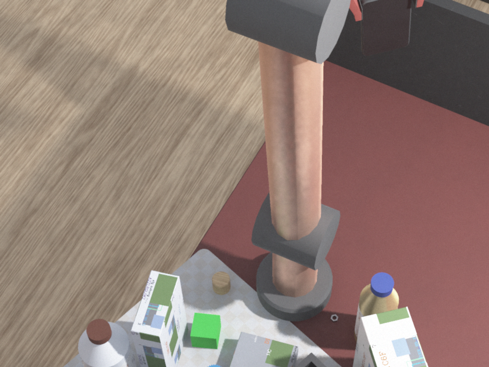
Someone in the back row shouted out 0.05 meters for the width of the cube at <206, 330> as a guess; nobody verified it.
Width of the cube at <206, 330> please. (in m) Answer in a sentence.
Measured across, the cube at <206, 330> comes to 0.04 meters.
